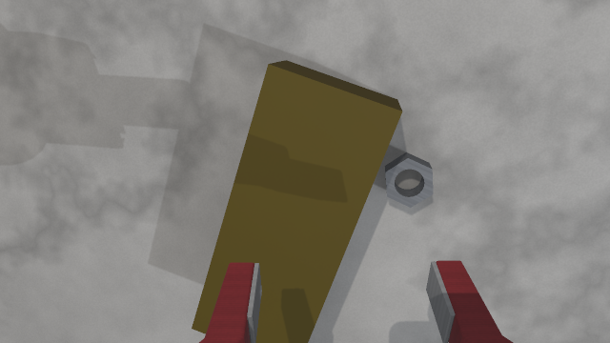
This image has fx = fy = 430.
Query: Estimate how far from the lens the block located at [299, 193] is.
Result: 16.4 cm
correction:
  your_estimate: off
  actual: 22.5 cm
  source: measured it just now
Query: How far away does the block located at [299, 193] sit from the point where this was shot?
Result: 22.5 cm
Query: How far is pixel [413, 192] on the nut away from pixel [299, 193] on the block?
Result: 7.3 cm
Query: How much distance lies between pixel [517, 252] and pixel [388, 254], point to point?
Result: 7.8 cm
